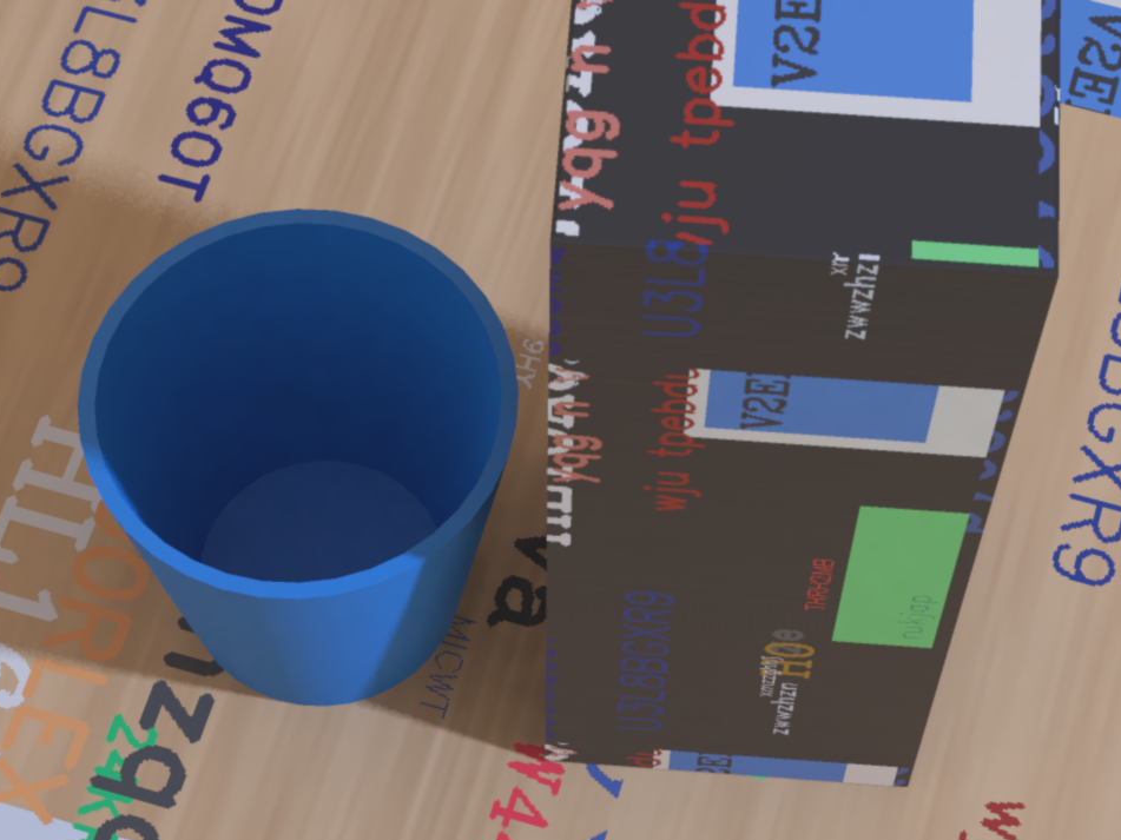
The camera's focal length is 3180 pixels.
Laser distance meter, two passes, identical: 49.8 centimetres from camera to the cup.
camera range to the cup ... 49.8 centimetres
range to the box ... 36.5 centimetres
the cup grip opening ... 6 centimetres
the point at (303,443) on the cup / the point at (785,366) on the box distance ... 14.8 centimetres
